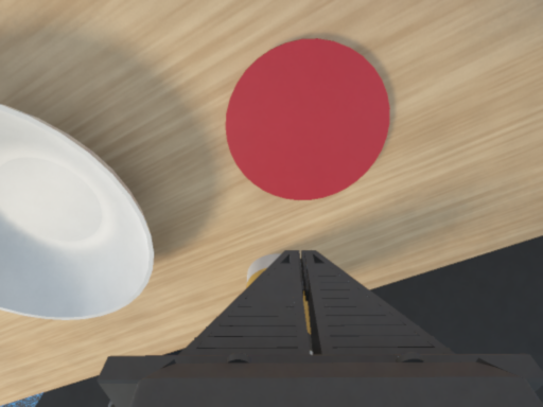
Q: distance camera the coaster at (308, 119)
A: 18.1 centimeters
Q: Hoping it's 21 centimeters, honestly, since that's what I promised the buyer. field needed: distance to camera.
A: 18.1 centimeters
